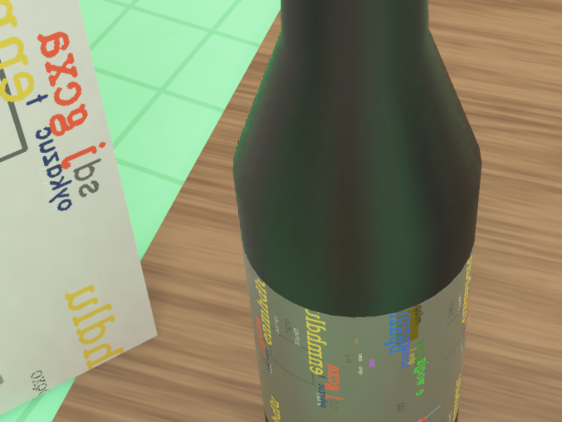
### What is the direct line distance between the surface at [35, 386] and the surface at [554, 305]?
approx. 185 mm

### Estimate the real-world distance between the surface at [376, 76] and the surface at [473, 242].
approx. 67 mm

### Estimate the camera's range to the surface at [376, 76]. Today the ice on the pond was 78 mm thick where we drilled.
approx. 241 mm

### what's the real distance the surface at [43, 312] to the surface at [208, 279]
approx. 75 mm

